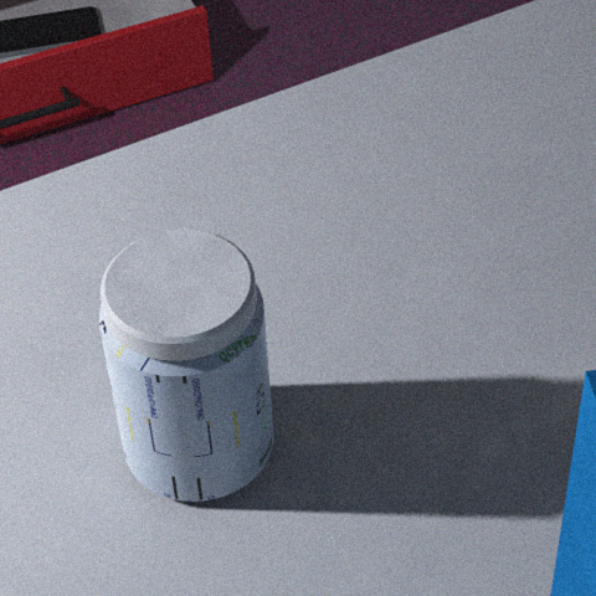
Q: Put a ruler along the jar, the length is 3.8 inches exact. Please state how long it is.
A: 3.8 inches
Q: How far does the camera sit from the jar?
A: approximately 20 inches
